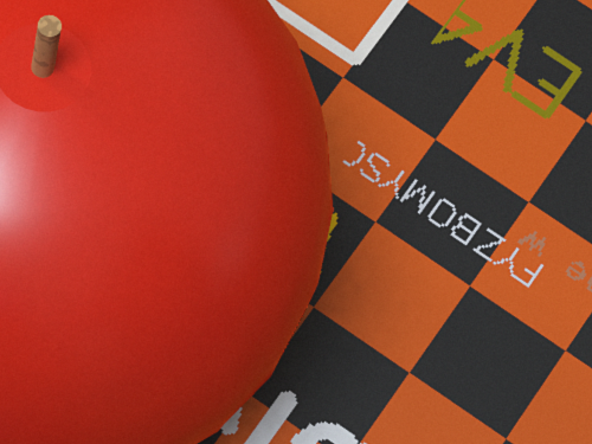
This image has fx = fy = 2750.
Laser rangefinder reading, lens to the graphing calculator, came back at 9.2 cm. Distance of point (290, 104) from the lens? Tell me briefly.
Along the camera's viewing axis, point (290, 104) is 31.1 cm out.
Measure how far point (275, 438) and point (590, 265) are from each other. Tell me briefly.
The vector from point (275, 438) to point (590, 265) has a length of 5 cm.
